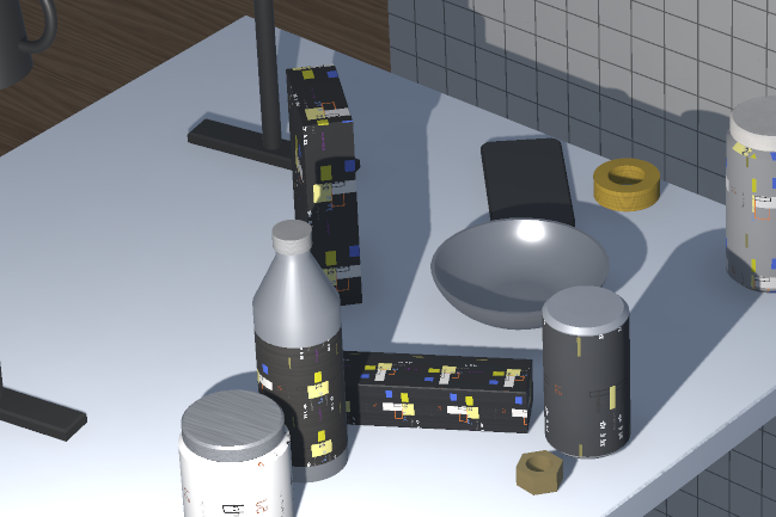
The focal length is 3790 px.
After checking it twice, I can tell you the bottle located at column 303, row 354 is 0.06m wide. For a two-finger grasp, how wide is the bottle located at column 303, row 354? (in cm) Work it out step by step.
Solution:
Physical size = 6.0 cm, as given
There's nothing to calculate: the width is 6.0 cm.
